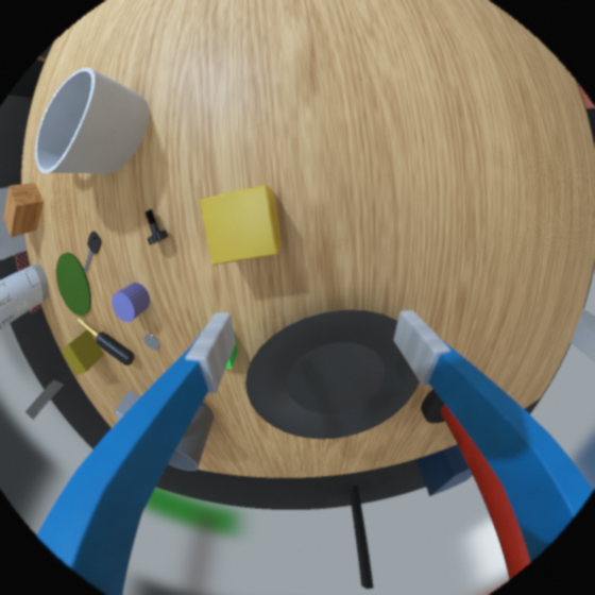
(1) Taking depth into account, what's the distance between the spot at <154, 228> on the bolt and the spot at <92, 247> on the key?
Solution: 4.2 in.
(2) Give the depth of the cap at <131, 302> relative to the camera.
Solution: 6.4 in.
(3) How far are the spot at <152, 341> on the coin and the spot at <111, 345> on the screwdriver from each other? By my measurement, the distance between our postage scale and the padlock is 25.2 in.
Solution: 2.6 in.
